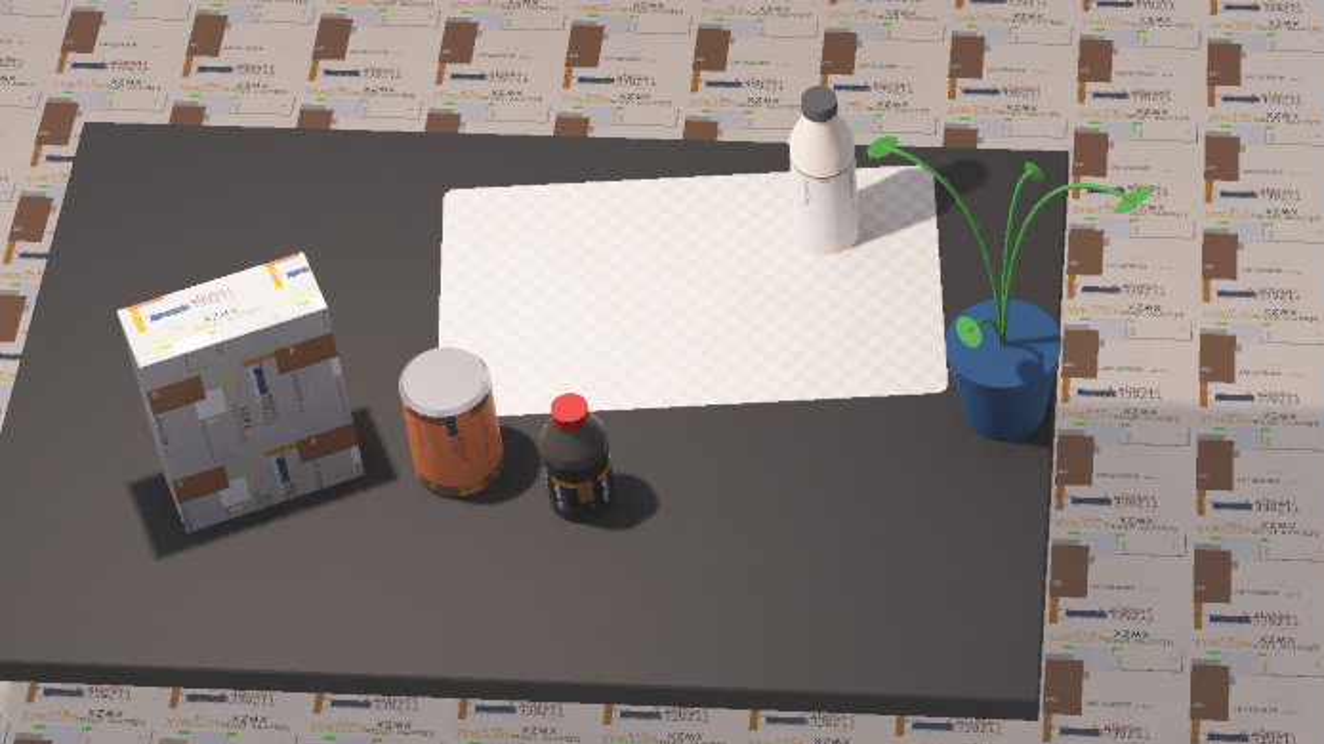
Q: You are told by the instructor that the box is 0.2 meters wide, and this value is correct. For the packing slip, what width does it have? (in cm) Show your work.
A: Actual span = 20.0 cm (your figure)
No estimate is needed, so the answer is 20.0 cm.
